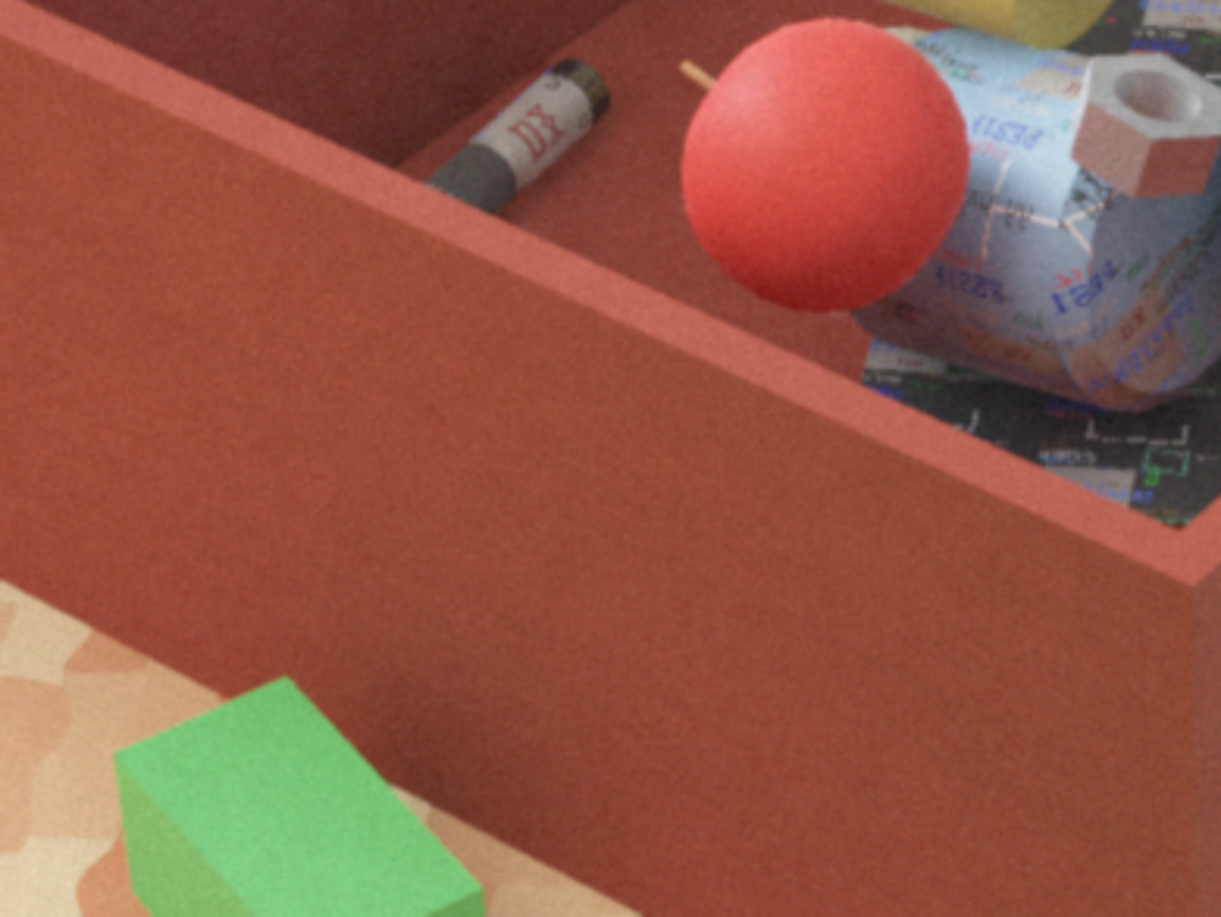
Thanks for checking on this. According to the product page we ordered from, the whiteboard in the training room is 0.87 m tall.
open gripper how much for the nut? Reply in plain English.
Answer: For the nut, the width is 0.03 m.
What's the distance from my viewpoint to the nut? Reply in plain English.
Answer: In camera coordinates, the nut has a depth of 1.48 m.
